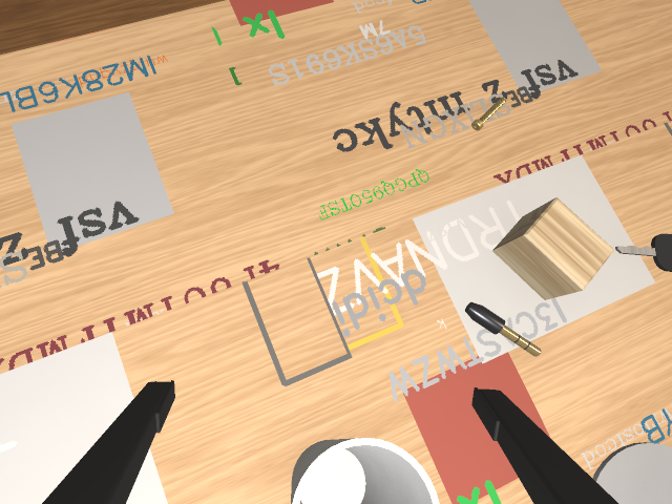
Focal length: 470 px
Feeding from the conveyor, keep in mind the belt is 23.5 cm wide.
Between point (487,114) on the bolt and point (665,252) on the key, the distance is 16.1 cm.
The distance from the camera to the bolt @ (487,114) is 35.9 cm.
